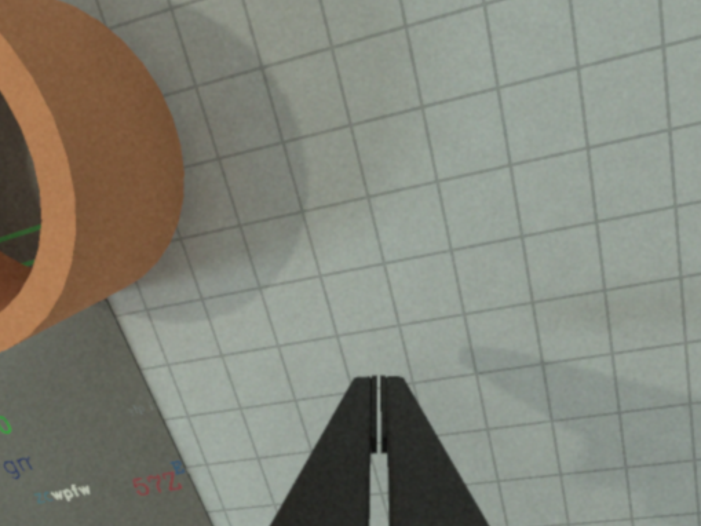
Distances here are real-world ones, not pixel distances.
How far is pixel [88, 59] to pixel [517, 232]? Roughly 11.9 cm
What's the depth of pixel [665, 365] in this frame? Roughly 15 cm
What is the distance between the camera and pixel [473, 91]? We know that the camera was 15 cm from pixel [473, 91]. 15 cm
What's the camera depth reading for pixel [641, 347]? Roughly 16 cm
